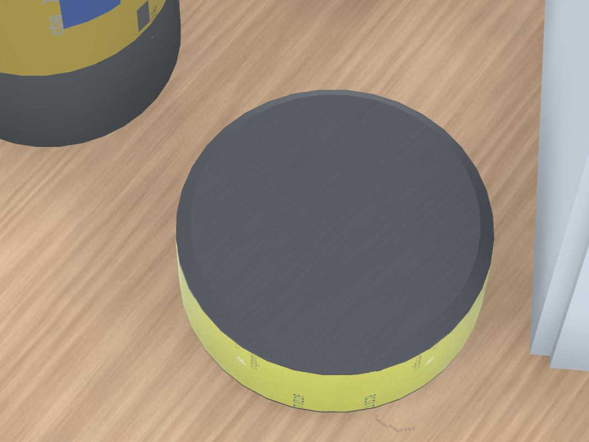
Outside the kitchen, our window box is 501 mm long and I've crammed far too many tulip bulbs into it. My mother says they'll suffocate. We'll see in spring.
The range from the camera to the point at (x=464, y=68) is 601 mm.
